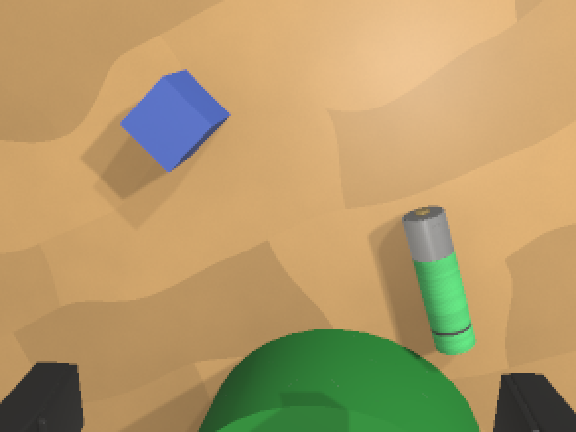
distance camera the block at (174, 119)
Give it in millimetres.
198 mm
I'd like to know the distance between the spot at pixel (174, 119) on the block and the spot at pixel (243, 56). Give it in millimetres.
34 mm
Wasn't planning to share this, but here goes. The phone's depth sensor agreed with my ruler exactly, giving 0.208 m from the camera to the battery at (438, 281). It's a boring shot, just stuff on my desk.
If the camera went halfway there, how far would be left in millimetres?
104 mm
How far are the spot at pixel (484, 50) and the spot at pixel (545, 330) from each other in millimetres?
101 mm
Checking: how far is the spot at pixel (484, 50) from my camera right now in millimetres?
196 mm
